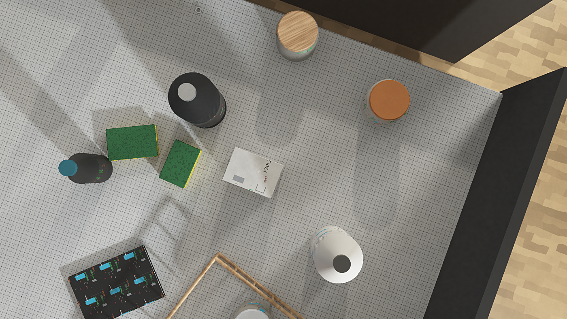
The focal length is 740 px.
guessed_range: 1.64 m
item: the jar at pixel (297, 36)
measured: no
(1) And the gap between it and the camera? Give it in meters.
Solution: 1.45
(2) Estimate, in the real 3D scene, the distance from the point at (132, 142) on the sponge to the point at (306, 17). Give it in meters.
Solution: 0.44
